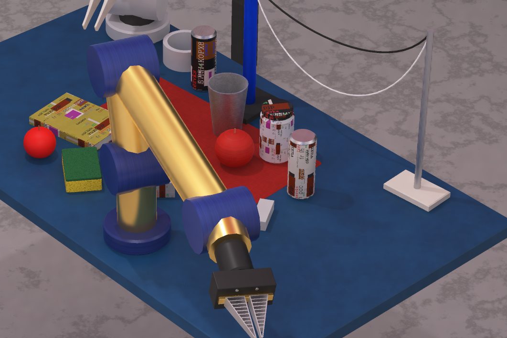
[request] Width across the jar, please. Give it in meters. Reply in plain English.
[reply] The span of the jar from edge to edge is 0.06 meters.
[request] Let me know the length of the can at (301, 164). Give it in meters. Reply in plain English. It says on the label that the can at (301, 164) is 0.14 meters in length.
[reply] The span of the can at (301, 164) along its longest direction is 0.14 meters.
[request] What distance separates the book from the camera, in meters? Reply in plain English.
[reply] The book is at a depth of 3.83 meters.
